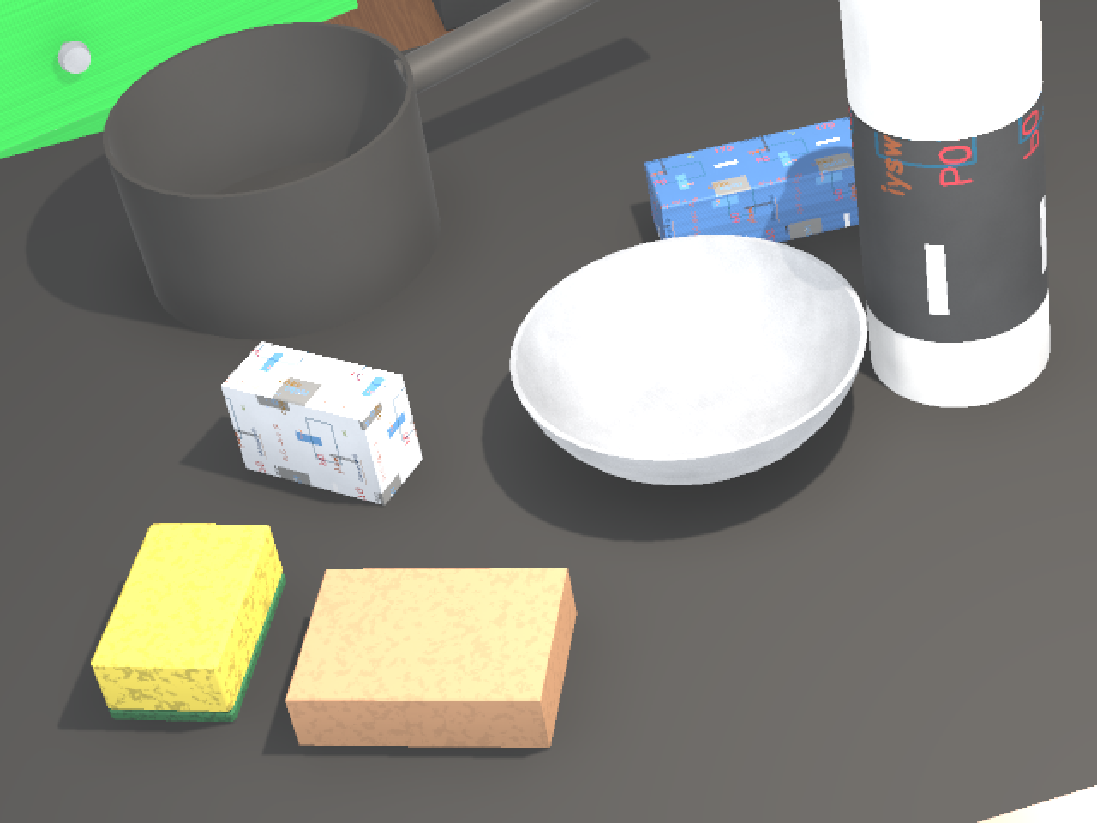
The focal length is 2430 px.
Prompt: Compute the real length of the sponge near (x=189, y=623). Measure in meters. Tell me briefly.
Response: 0.097 m.

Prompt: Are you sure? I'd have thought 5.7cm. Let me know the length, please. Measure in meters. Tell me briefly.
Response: Estimated 0.097 m.

